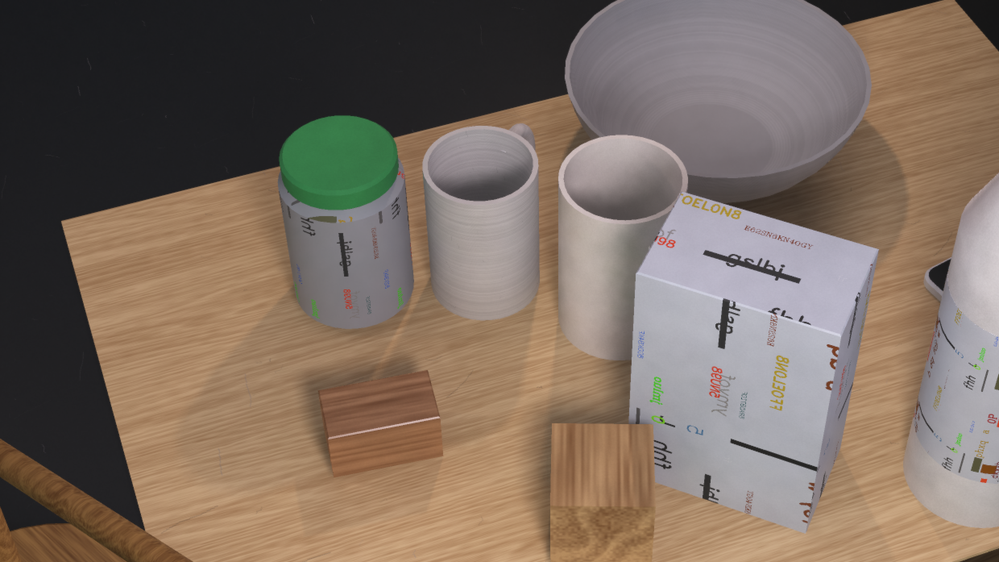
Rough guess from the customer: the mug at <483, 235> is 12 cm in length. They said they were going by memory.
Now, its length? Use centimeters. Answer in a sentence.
The span of the mug at <483, 235> along its longest direction is 11.5 cm.
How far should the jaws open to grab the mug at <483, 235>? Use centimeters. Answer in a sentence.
The physical width of the mug at <483, 235> comes out to 6.4 cm.
